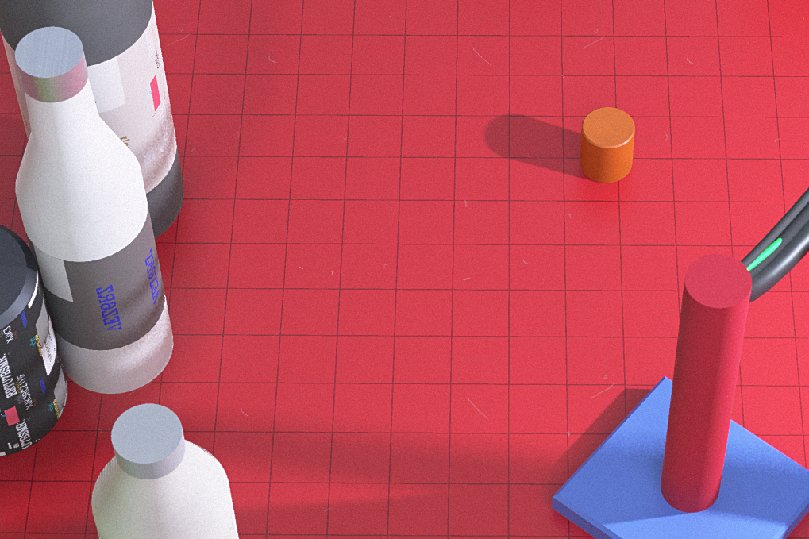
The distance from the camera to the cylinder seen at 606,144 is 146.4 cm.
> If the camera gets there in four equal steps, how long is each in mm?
That comes to 366 mm.
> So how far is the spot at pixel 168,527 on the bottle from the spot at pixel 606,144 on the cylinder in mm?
I get 427 mm.
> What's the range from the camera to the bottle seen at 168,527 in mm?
The camera is 1175 mm from the bottle seen at 168,527.
